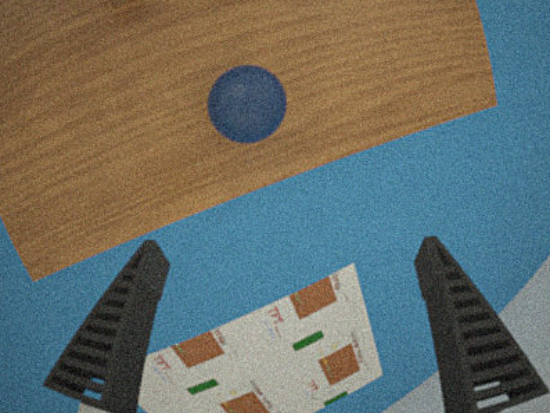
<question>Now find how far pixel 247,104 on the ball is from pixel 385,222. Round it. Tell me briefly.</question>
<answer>Close to 20 cm.</answer>
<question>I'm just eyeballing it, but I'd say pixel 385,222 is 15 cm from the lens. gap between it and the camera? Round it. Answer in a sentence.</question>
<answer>The depth is 31 cm.</answer>
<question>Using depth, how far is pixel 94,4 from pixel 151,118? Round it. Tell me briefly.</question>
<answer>Roughly 11 cm in a straight line.</answer>
